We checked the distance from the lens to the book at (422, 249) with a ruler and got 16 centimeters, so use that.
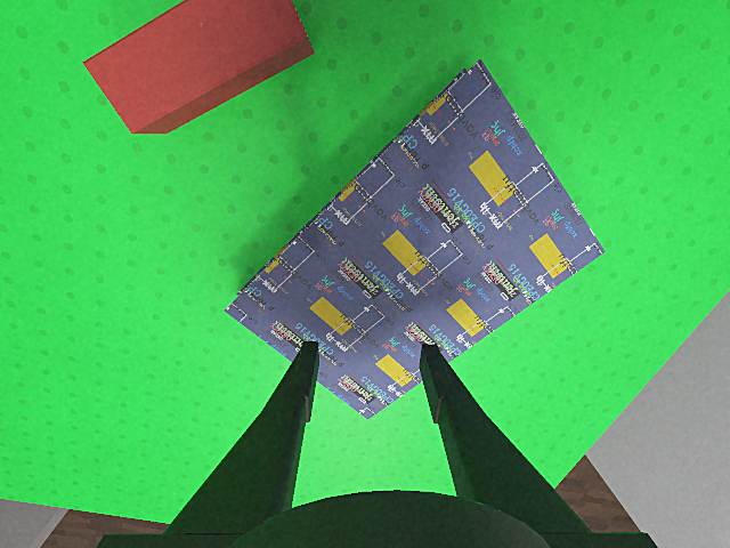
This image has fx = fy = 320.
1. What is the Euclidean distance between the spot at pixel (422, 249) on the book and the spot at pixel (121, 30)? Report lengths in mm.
165
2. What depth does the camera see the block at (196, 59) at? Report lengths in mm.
118
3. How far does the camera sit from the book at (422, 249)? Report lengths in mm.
160
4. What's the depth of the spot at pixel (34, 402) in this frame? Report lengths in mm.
217
